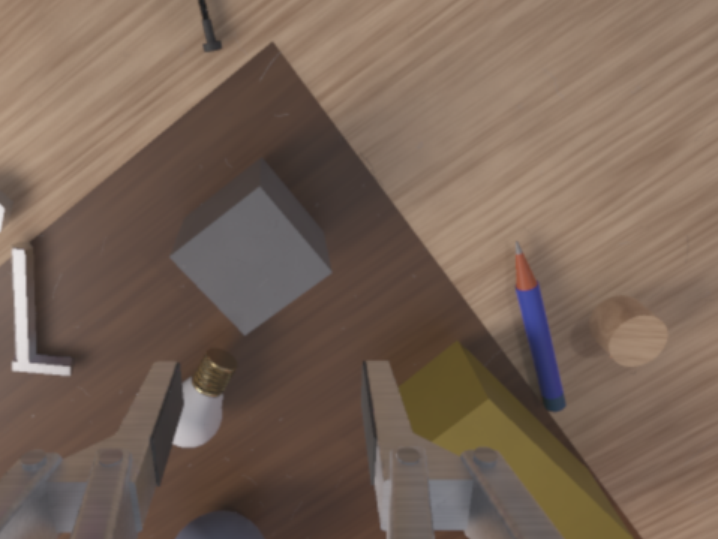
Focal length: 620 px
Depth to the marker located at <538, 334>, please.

31 centimeters

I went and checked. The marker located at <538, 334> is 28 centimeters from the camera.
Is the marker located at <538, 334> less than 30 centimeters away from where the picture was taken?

yes

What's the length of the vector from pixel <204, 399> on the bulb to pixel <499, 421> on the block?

12 centimeters

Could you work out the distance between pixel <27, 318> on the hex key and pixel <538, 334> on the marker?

22 centimeters

